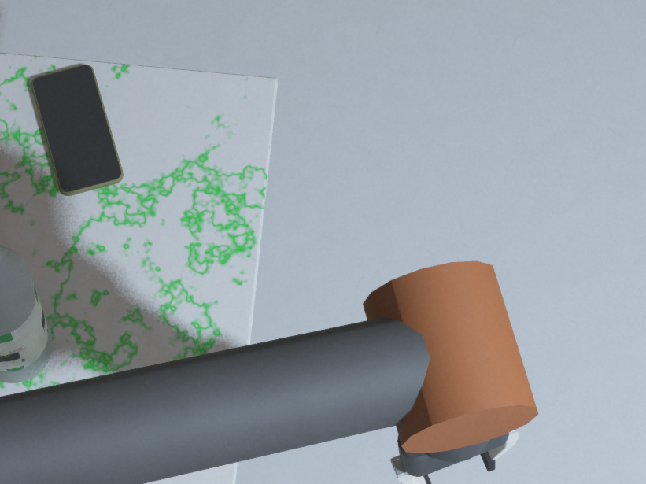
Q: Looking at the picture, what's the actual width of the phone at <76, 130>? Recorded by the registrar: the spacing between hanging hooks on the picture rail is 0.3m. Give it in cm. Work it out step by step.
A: Distance ≈ 178.8 cm
Edge pixels: (46, 138), (108, 121)
Apparent size = √((108 - 46)² + (138 - 121)²) = 64 px
Focal length ≈ 1700 px
Physical size = distance · apparent size / focal length = 178.8 · 64 / 1700 = 6.7 cm
